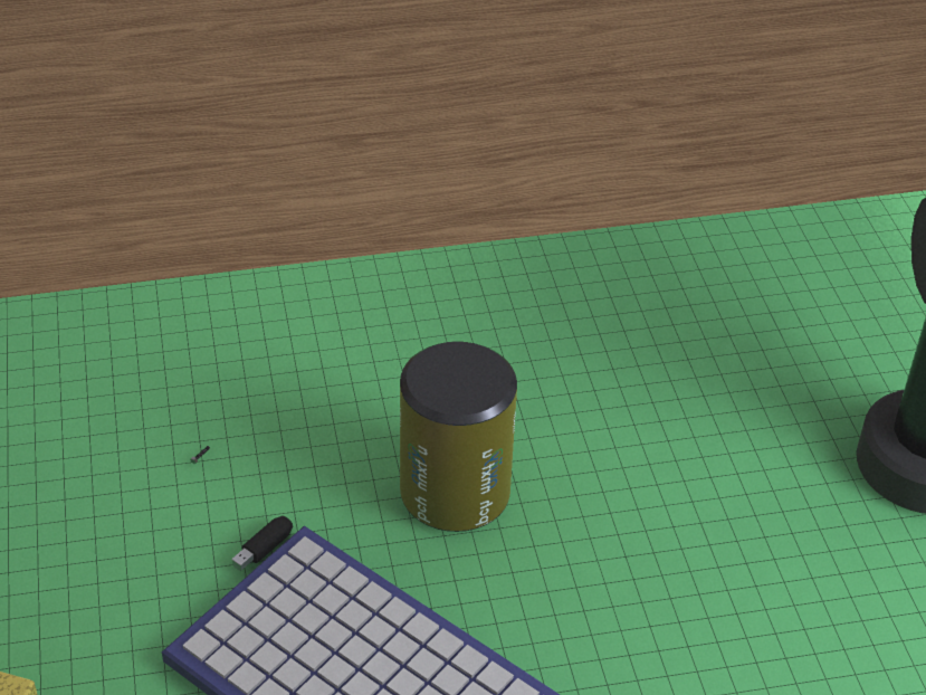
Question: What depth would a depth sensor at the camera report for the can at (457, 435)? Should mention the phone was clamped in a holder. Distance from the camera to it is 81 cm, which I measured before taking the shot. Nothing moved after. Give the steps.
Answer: Depth: about 81.0 cm (from the question)
There's nothing to calculate: the depth is 81.0 cm.
